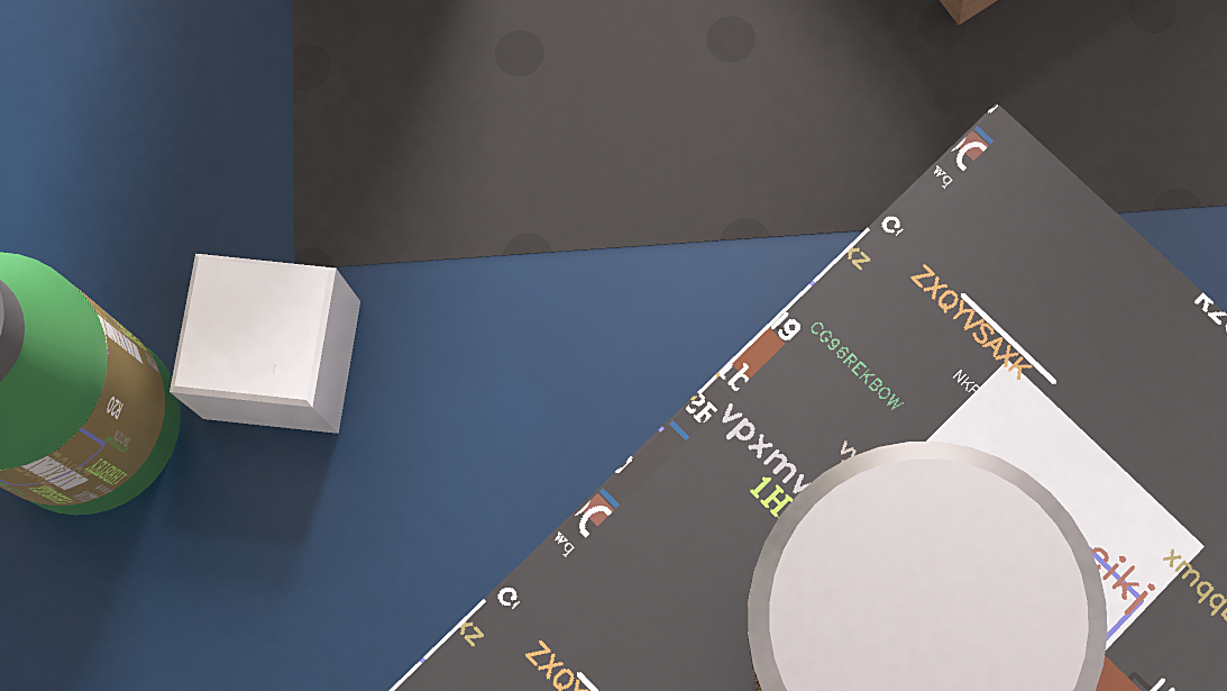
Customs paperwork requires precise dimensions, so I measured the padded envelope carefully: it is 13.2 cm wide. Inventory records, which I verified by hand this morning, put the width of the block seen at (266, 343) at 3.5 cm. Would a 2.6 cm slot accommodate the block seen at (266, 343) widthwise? no
